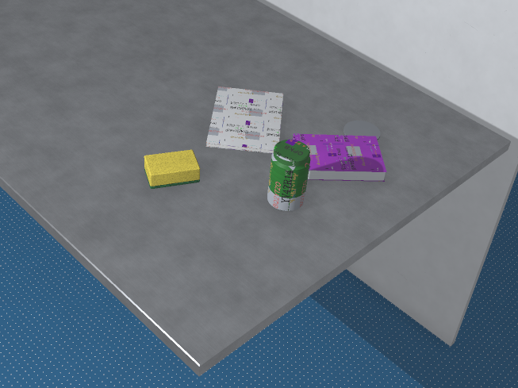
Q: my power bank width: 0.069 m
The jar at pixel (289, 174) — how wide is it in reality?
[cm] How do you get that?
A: Distance from the camera ~ 142.3 cm
Edges: (270, 173), (307, 177)
Span in the image = sqrt((307 - 270)**2 + (177 - 173)**2) = 37 px
Focal length ~ 740 px
True span = distance from the camera * span in the image / focal length = 142.3 * 37 / 740 = 7.1 cm
